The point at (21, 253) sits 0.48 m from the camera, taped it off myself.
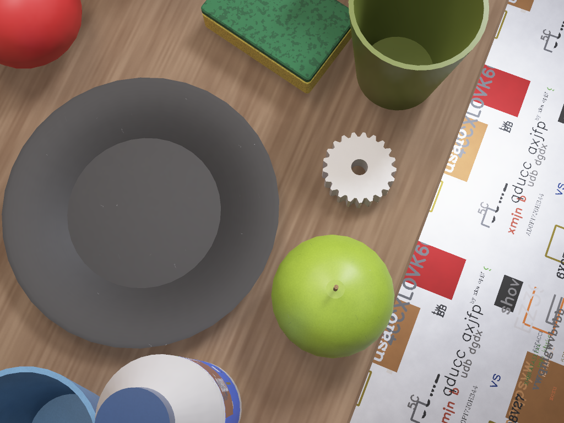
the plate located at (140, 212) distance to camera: 0.5 m.
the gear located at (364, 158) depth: 0.49 m.
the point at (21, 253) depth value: 0.48 m.
